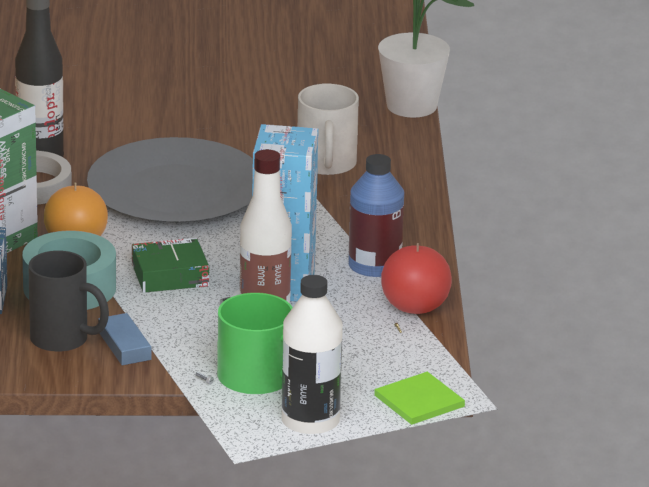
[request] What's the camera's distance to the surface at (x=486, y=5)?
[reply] ~23.7 ft.
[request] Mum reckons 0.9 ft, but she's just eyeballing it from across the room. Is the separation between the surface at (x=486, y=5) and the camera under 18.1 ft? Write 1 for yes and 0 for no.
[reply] 0
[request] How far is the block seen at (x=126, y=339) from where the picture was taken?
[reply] ~13.6 ft.
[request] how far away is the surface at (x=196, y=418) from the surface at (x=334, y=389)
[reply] ~6 ft.
